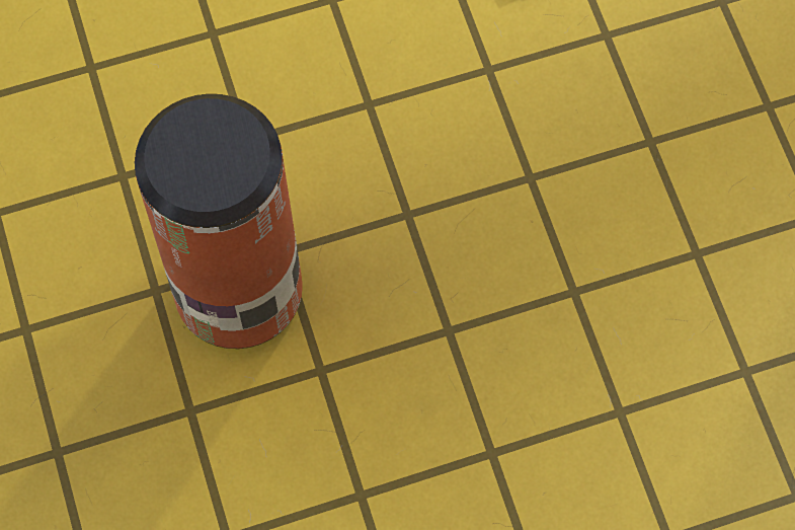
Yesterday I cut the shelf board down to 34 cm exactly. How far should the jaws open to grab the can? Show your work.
Distance from the camera ≈ 75.6 cm
Edges: (156, 240), (289, 202)
Apparent size = √((289 - 156)² + (240 - 202)²) = 138 px
Focal length ≈ 2050 px
True size = distance from the camera × apparent size / focal length = 75.6 × 138 / 2050 = 5.1 cm
